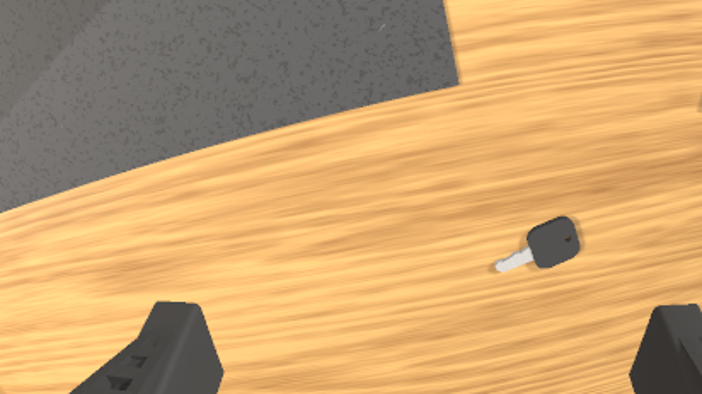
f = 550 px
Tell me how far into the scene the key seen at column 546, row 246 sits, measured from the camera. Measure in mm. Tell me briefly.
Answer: Measured from the camera, the key seen at column 546, row 246 is 275 mm away.
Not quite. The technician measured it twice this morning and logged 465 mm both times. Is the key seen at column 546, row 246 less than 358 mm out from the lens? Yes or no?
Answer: no
